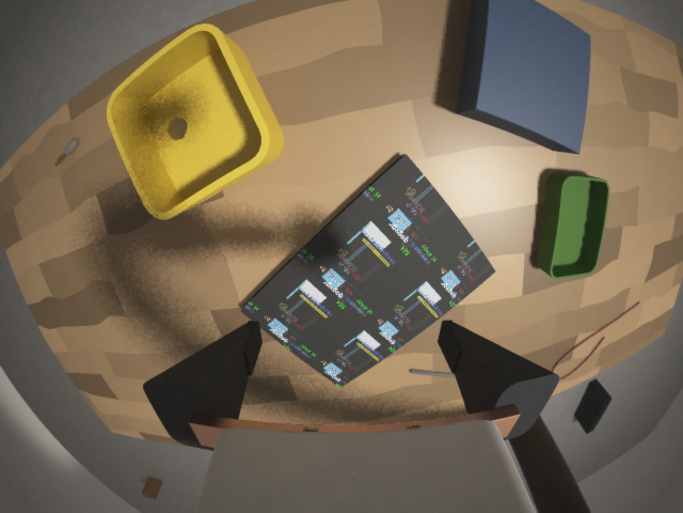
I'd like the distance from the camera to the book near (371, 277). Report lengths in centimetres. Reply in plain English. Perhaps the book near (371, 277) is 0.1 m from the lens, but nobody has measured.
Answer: Roughly 26.2 cm.
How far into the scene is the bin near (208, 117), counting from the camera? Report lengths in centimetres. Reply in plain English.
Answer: I'd estimate 21.5 cm.
